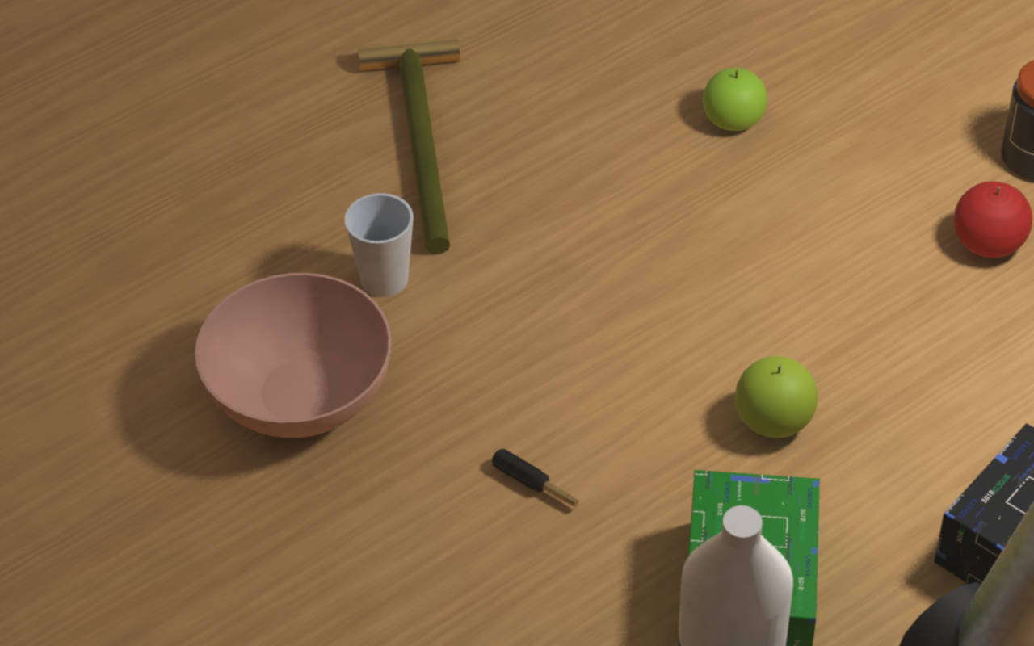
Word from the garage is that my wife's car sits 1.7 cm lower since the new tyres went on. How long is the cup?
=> 10 cm.
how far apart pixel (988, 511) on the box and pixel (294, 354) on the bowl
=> roughly 69 cm
